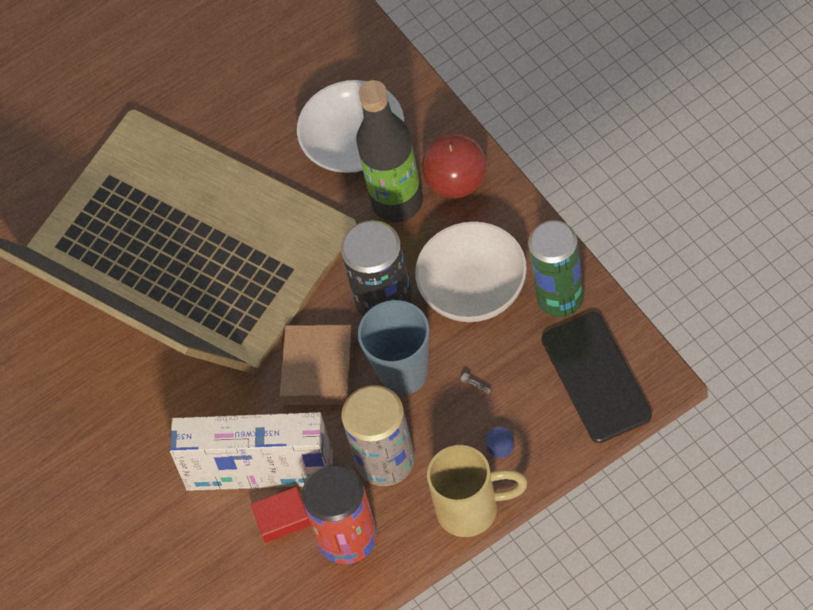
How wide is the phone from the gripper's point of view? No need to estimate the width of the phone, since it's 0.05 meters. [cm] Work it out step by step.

Actual size ~ 5.0 cm, as given
There's nothing to calculate: the width is 5.0 cm.
